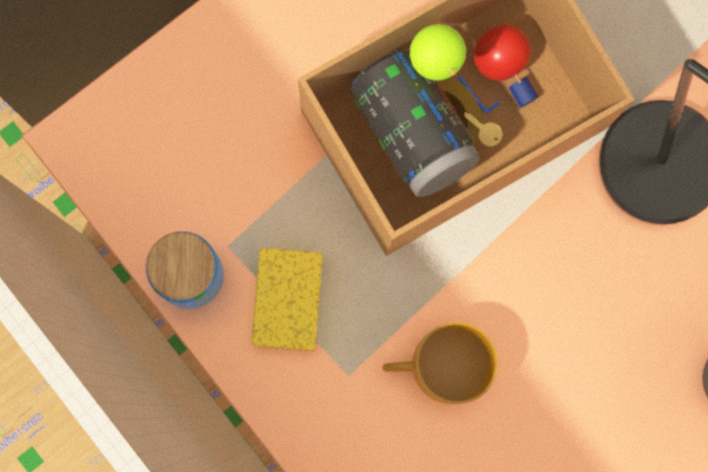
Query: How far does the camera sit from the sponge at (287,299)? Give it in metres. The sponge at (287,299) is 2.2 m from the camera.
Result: It's 2.2 m away.
